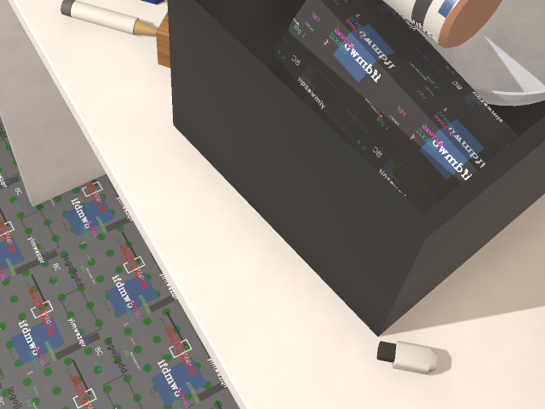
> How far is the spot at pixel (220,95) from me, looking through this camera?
It's roughly 66.7 cm from the lens.
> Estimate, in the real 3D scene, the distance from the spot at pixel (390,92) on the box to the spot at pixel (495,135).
That's roughly 8.9 cm.
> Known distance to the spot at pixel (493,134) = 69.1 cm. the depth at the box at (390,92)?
Depth: 67.9 cm.
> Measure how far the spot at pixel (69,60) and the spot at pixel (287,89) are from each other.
29.7 cm
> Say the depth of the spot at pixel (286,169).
The camera is 65.3 cm from the spot at pixel (286,169).
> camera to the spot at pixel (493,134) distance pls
From what you told me, 69.1 cm.
